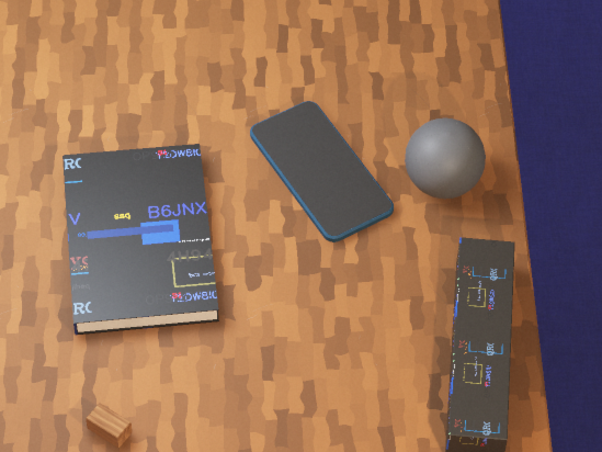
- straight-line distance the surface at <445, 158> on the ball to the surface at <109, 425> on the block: 1.2 feet
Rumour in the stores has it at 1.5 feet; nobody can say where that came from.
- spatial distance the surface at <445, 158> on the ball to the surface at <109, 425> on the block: 1.2 feet
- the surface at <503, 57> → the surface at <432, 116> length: 0.3 feet
